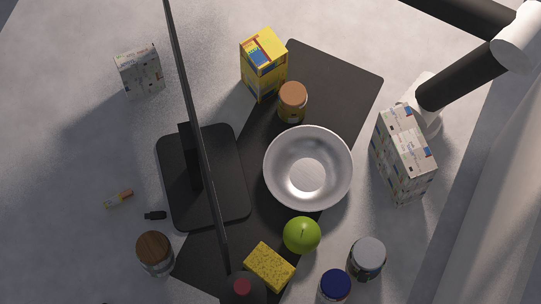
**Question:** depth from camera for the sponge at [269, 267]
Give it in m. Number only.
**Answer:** 2.06

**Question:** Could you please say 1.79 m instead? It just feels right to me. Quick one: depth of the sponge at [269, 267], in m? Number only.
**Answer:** 2.06

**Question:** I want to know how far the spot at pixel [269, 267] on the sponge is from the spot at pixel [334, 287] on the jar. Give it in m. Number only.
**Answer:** 0.15

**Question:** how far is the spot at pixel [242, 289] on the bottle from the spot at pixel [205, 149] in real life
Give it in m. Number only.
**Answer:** 0.48

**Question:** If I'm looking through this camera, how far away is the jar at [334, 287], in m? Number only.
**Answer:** 2

